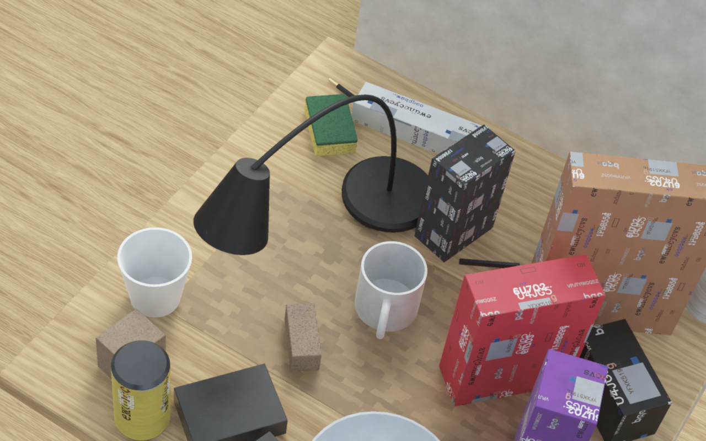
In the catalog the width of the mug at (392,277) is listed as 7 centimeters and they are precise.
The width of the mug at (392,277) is 7 centimeters.
